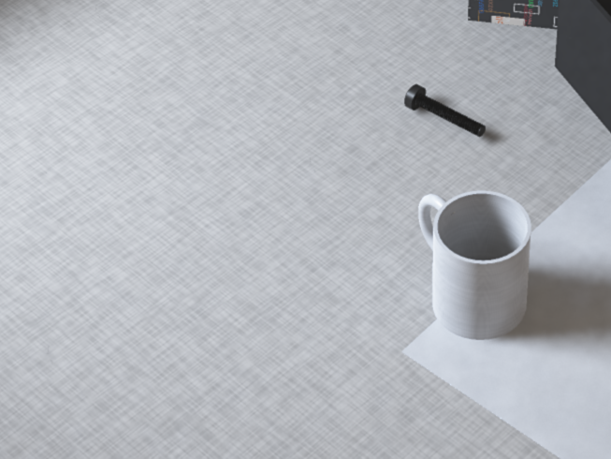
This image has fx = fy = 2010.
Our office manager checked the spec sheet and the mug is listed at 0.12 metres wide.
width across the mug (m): 0.12
